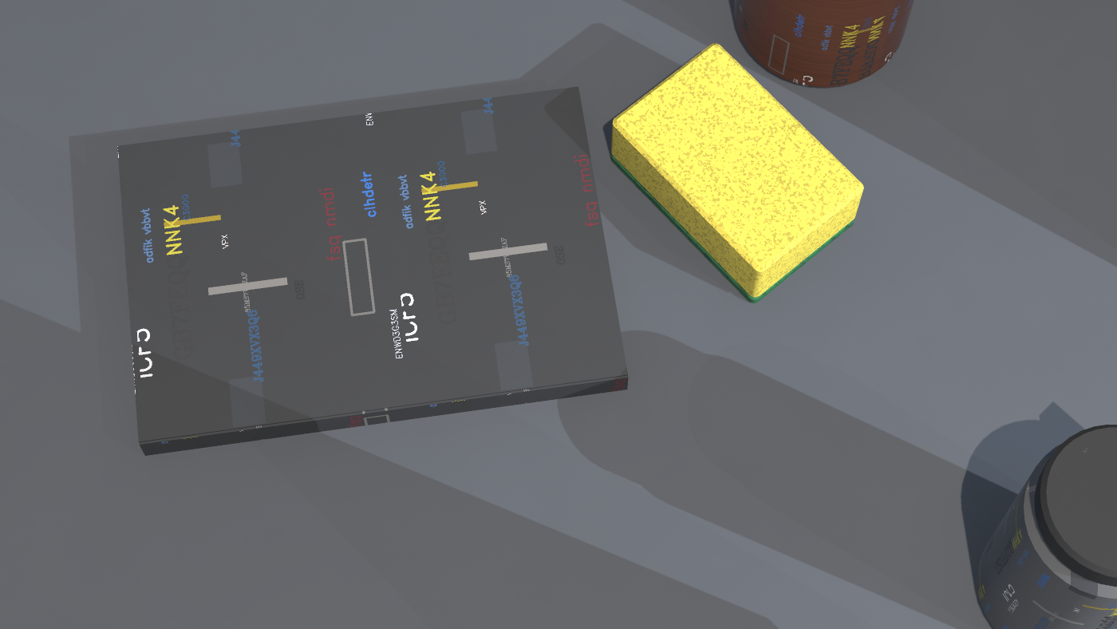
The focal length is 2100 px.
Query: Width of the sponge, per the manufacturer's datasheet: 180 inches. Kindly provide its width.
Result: That 180 inches doesn't fit this picture. I'd estimate 2.9 inches.
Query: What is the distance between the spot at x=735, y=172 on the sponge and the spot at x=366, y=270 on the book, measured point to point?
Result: 7 inches
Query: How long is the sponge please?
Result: 4.3 inches
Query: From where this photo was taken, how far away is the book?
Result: 38.4 inches
